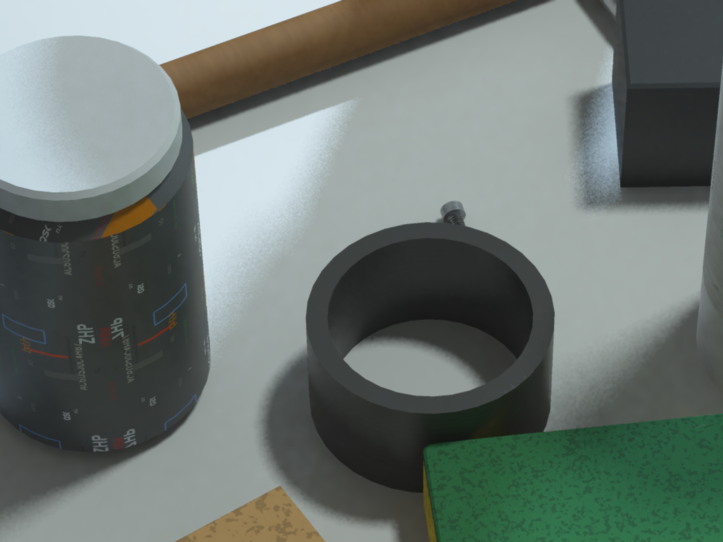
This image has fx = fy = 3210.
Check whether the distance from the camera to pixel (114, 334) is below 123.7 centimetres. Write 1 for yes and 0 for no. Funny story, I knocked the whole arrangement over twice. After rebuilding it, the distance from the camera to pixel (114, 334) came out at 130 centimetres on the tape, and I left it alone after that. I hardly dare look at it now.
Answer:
0.
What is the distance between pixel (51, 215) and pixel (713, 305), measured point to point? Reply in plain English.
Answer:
A straight line from pixel (51, 215) to pixel (713, 305) would be 29 centimetres long.
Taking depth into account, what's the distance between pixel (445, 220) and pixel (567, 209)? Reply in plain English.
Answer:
The vector from pixel (445, 220) to pixel (567, 209) has a length of 5.6 centimetres.
